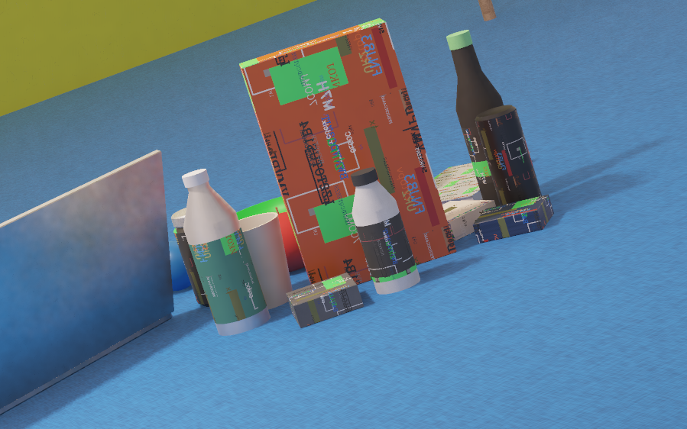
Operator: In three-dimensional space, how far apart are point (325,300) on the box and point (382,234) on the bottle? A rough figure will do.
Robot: Approximately 0.1m
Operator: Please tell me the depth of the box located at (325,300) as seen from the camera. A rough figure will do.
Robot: Approximately 2.3m
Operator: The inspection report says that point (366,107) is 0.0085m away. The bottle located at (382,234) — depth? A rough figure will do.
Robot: Approximately 2.3m
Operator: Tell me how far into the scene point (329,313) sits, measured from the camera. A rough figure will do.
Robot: Approximately 2.3m
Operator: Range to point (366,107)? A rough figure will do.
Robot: 0.0085m can't be right. It looks like about 2.4m.
